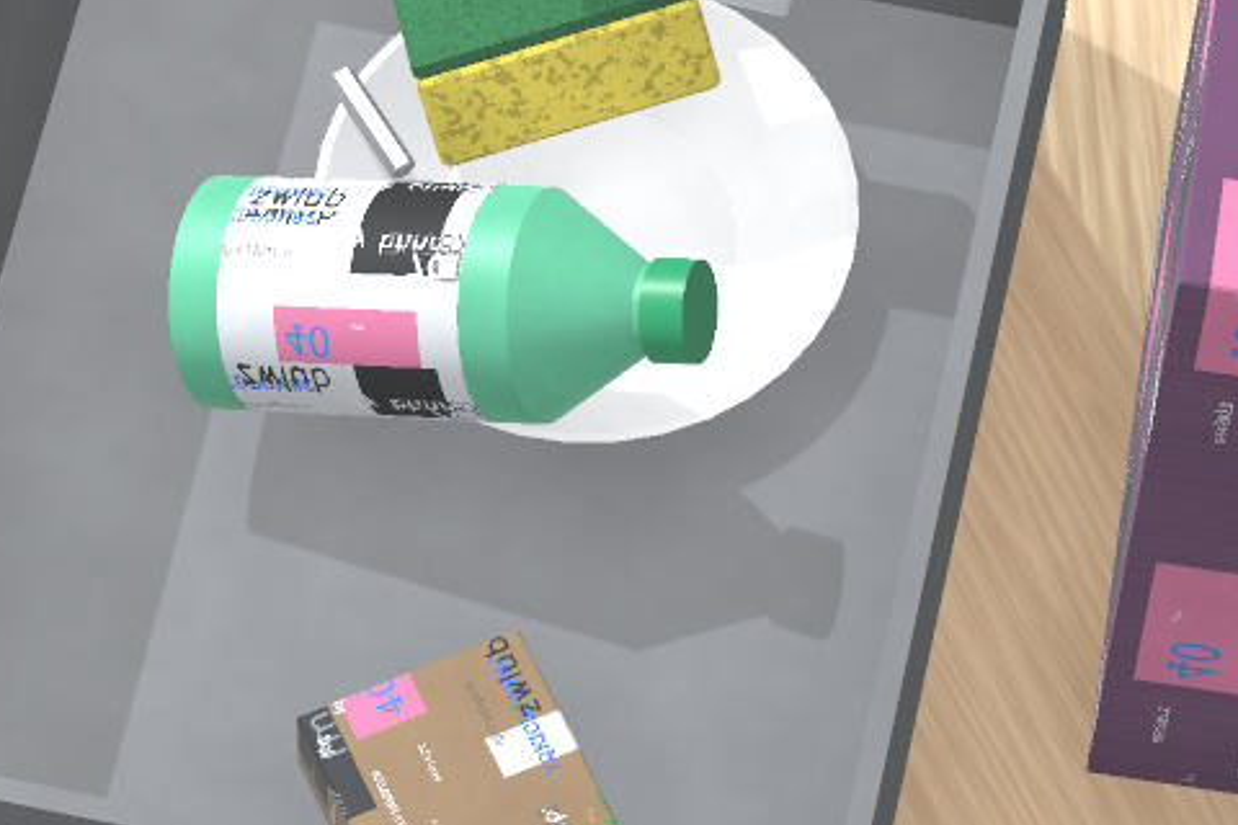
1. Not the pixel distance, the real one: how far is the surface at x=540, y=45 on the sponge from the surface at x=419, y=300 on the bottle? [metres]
Estimated: 0.11 meters.
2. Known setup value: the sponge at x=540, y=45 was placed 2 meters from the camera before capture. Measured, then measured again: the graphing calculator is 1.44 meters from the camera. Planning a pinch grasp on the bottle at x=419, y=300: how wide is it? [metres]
0.07 meters
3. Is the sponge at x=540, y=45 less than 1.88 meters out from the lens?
no
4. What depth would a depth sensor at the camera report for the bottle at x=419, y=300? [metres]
The depth is 1.94 meters.
